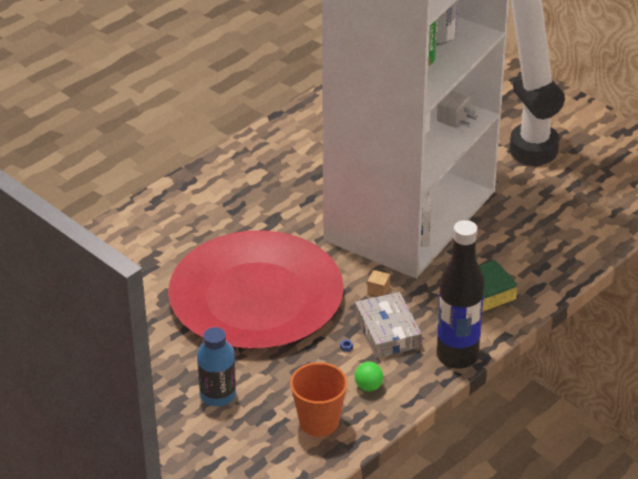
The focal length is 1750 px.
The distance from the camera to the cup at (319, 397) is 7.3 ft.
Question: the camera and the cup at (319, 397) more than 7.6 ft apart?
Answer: No.

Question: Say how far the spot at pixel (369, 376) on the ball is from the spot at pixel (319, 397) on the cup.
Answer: 0.2 ft.

